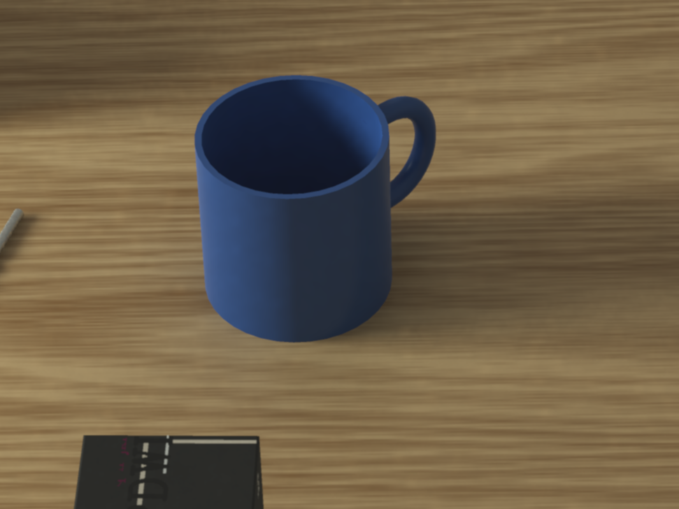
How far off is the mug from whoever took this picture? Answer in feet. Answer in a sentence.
That's 4.3 ft.
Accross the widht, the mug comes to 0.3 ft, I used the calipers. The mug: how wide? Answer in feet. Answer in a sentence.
I'll go with the given 0.3 ft.
